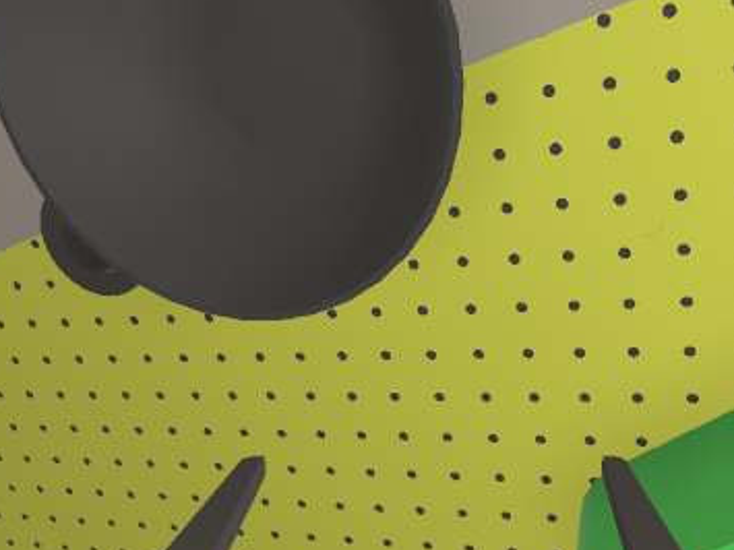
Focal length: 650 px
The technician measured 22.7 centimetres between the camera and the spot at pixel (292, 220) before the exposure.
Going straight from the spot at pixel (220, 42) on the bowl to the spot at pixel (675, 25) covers 14.7 centimetres.
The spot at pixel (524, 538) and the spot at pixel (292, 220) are 15.9 centimetres apart.
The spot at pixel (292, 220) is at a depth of 22.7 centimetres.
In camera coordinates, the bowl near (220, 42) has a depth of 22.2 centimetres.
